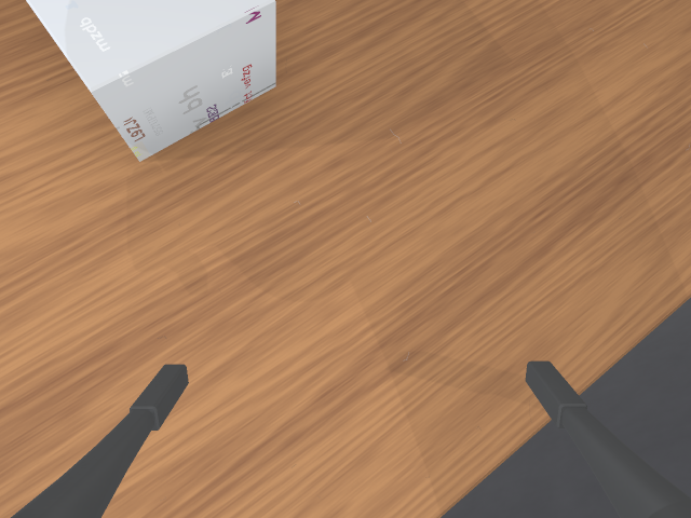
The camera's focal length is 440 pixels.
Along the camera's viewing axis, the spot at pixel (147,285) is 7.2 in out.
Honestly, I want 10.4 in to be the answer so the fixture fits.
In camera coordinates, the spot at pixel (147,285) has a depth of 7.2 in.
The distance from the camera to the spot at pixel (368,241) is 7.9 in.
